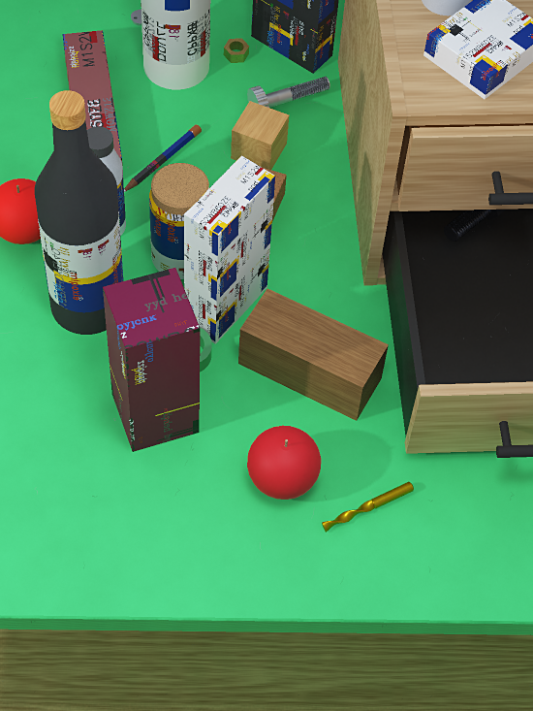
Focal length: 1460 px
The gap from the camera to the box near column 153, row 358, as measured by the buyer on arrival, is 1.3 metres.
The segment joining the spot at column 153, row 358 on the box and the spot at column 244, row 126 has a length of 0.4 metres.
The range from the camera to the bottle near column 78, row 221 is 1.3 metres.
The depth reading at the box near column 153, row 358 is 1.3 metres.
